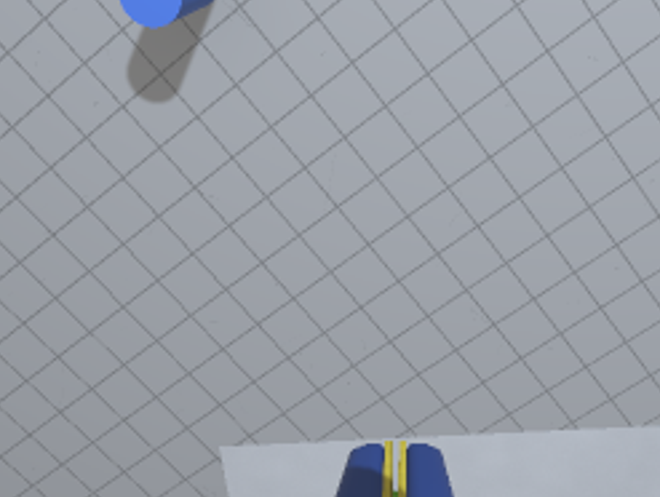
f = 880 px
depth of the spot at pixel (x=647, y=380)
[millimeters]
411
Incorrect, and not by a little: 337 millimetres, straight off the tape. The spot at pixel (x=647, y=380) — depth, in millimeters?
337
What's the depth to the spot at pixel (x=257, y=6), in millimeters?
303
